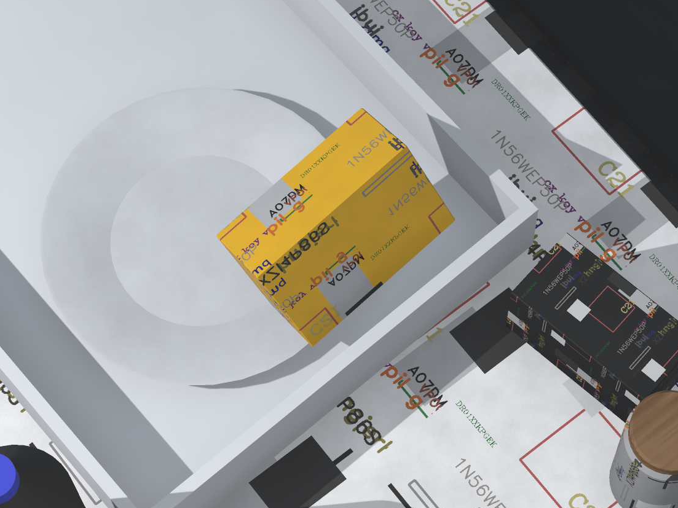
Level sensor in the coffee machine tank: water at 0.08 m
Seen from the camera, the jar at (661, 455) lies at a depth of 1.59 m.
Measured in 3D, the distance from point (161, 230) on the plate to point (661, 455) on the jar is 0.46 m.
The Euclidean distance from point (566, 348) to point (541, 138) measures 0.21 m.
